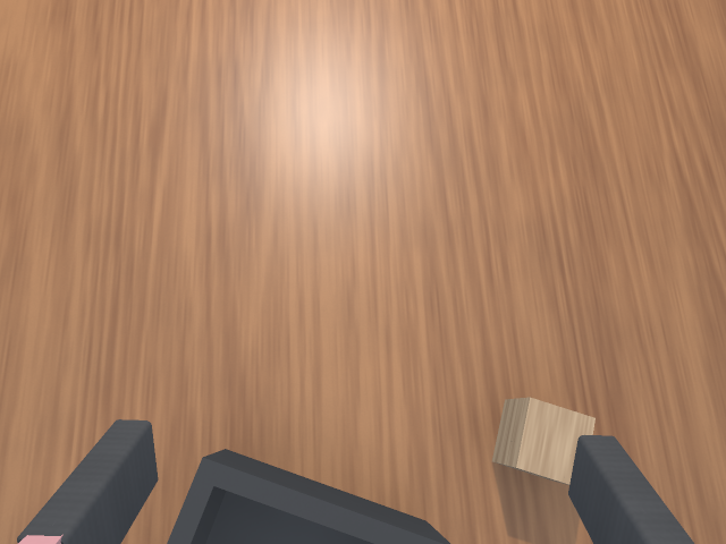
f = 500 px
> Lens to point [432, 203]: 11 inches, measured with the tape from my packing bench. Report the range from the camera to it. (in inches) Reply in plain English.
The stated value is 11 inches.
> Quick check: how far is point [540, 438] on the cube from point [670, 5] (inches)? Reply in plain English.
It comes to 12 inches.
